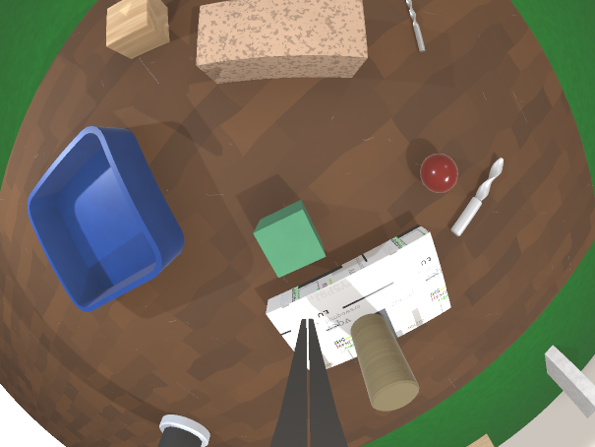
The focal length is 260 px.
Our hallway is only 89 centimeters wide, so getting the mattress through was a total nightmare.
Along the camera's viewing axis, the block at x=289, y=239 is 19.4 centimeters out.
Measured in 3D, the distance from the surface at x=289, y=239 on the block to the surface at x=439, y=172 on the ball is 13.4 centimeters.
